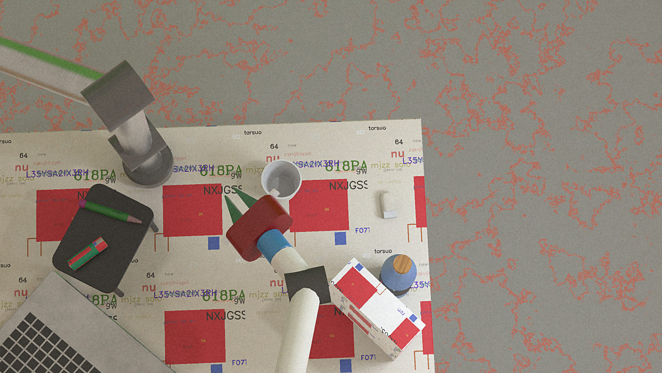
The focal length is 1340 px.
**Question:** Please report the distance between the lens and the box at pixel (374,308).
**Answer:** 7.1 feet

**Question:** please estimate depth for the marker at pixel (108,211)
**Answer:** 7.5 feet

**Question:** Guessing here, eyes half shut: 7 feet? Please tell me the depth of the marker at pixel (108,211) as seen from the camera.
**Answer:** 7.5 feet

